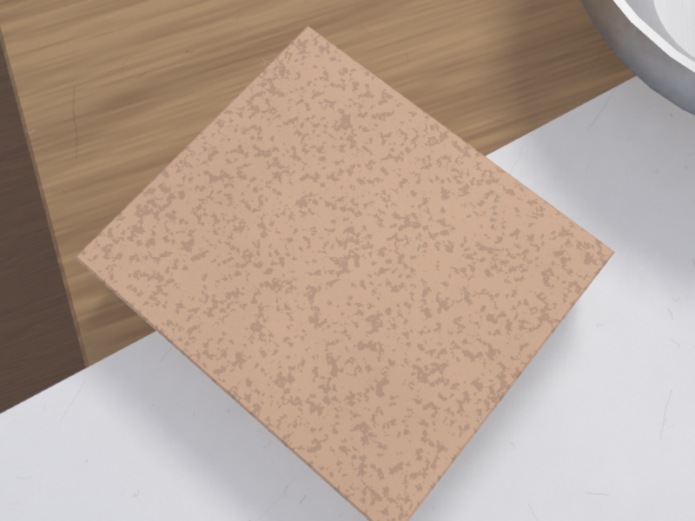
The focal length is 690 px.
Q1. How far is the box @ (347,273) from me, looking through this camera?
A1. The camera is 8.5 in from the box @ (347,273).

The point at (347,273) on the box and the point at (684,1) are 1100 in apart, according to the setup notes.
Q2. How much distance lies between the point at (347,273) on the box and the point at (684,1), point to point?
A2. I think there's been a mix-up: it looks like 7.4 in, not 1100 in.

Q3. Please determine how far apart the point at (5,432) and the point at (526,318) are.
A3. I'd say 7 in.

